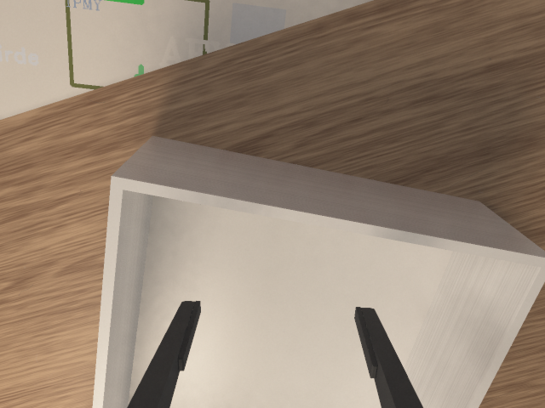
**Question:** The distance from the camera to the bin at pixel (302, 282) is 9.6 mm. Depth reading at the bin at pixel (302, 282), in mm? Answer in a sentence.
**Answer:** It looks closer to 255 mm, so I'd double-check that 9.6 mm.

